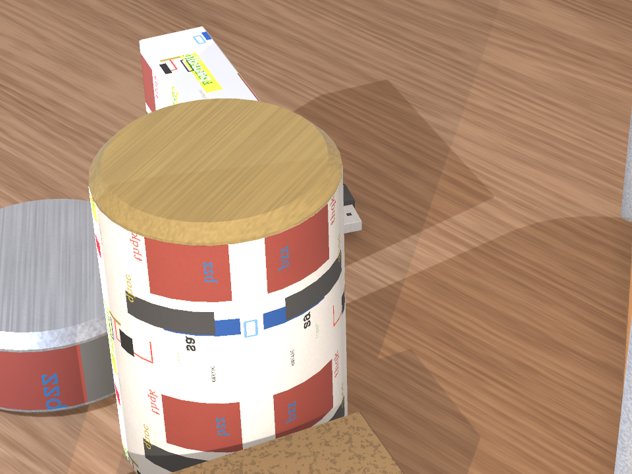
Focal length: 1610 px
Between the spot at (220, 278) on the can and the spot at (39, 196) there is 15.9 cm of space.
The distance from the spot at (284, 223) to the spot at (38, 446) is 10 cm.
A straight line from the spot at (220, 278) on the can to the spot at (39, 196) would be 15.9 cm long.
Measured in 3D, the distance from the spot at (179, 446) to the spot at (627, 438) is 14.5 cm.
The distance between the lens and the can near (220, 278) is 32.2 cm.
